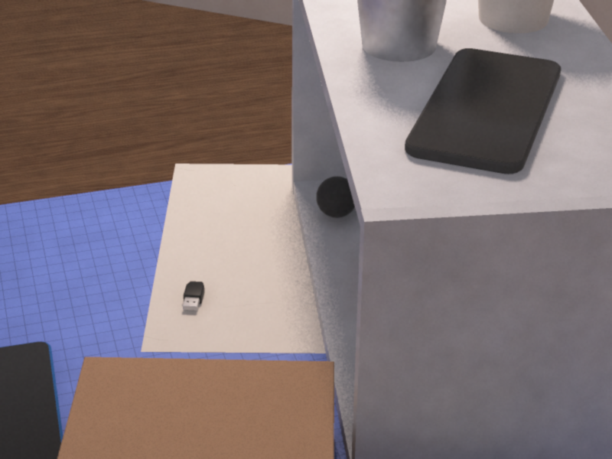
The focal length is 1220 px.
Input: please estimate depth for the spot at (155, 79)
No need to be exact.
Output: about 328 cm
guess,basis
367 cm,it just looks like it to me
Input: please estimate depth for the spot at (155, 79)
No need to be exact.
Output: about 328 cm
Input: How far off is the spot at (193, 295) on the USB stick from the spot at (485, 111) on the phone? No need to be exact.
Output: about 32 cm
